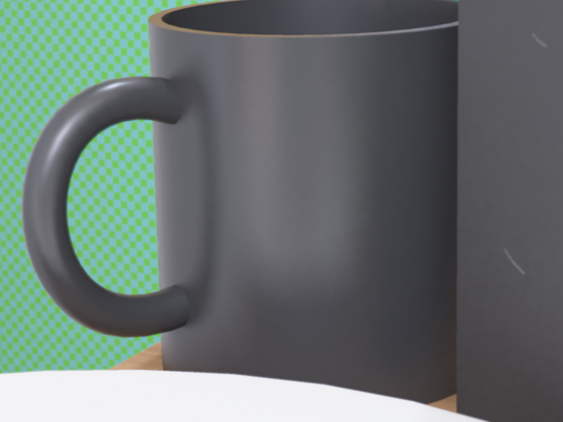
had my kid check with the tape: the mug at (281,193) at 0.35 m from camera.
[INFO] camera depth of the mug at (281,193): 0.35 m
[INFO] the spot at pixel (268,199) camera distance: 0.351 m
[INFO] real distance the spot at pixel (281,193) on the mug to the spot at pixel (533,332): 0.067 m
